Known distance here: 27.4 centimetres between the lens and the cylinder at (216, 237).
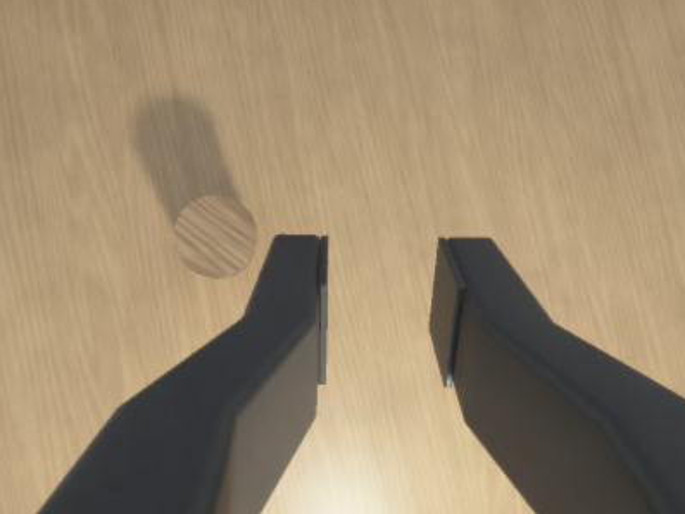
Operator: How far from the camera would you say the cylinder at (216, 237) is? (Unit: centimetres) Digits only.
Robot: 27.4
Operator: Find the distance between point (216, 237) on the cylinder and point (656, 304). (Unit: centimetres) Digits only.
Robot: 30.2
